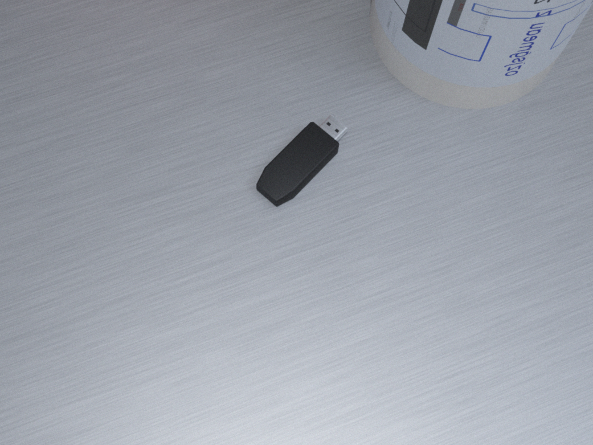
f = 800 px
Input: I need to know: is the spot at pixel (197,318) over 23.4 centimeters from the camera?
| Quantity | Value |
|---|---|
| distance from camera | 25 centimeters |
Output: yes
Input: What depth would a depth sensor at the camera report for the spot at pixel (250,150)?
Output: The camera is 27 centimeters from the spot at pixel (250,150).
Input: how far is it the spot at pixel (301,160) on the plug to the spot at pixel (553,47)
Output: I get 8.7 centimeters.
